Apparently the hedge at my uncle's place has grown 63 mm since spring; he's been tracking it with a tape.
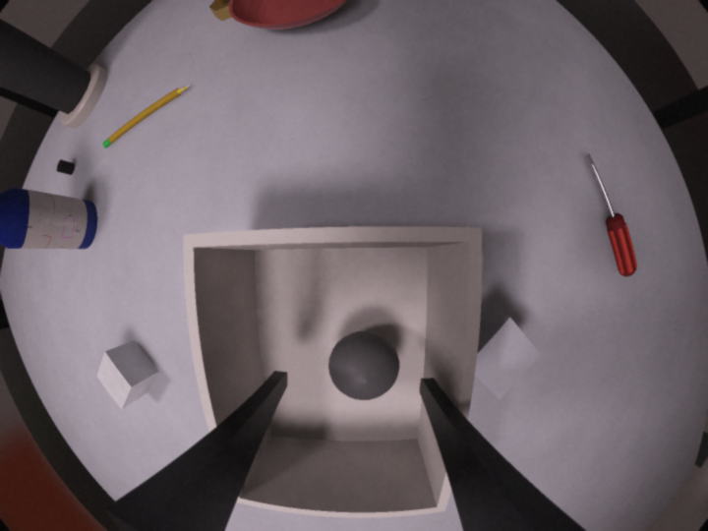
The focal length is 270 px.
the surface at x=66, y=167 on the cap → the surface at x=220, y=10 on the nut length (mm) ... 247
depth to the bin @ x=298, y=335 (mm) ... 178
